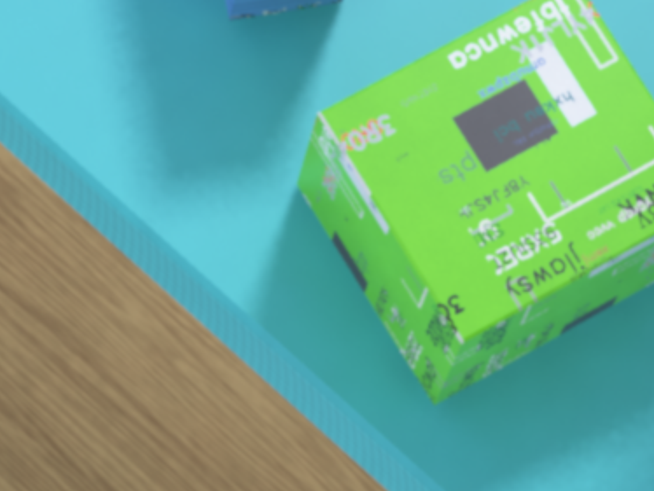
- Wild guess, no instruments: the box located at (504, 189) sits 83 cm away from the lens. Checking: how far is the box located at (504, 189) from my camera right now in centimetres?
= 111.1
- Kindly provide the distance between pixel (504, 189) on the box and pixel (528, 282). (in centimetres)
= 2.4
